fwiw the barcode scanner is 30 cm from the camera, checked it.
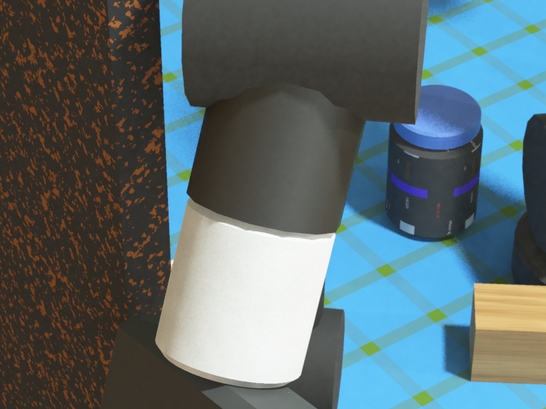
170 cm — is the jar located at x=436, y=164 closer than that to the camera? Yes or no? yes
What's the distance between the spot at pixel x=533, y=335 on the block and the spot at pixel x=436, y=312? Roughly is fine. 10 cm
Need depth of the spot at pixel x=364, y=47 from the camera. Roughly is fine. 59 cm
